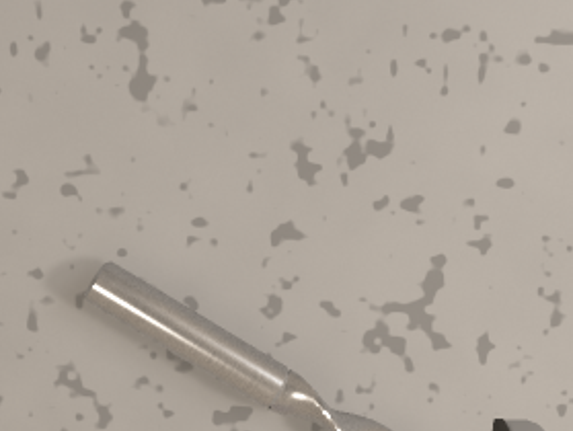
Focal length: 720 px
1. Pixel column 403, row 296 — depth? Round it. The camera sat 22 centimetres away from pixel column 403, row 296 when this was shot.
22 centimetres
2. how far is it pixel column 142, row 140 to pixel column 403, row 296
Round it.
~9 centimetres
